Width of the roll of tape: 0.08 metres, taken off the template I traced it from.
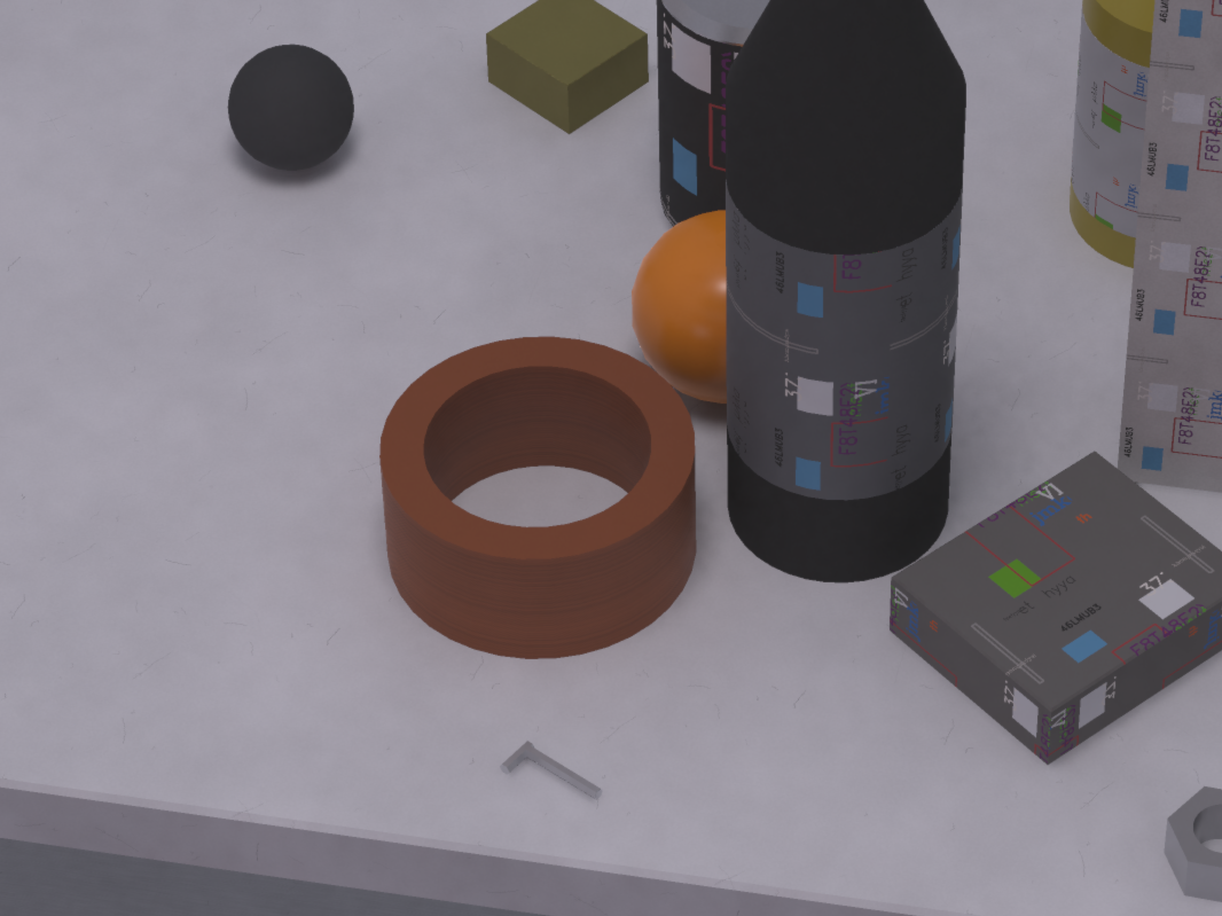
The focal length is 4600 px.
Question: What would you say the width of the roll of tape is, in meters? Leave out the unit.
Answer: 0.08

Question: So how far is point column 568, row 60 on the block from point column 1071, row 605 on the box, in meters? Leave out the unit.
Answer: 0.26

